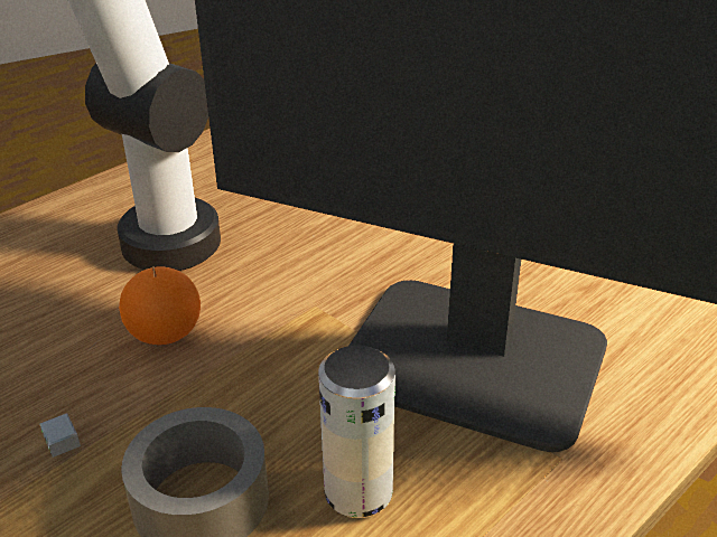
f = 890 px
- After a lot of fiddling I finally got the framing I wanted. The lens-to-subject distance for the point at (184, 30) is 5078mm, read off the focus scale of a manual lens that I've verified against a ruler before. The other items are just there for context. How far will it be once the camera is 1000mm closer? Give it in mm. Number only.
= 4078
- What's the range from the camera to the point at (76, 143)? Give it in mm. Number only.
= 3981
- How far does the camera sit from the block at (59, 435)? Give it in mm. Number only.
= 979
